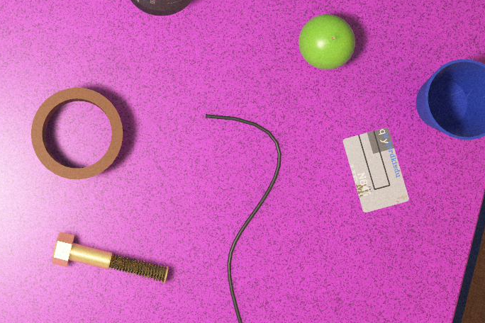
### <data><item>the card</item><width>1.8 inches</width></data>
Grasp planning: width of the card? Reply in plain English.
The width of the card is 1.8 inches.

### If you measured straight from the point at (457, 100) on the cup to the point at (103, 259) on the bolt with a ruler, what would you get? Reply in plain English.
Going straight from the point at (457, 100) on the cup to the point at (103, 259) on the bolt covers 15.1 inches.

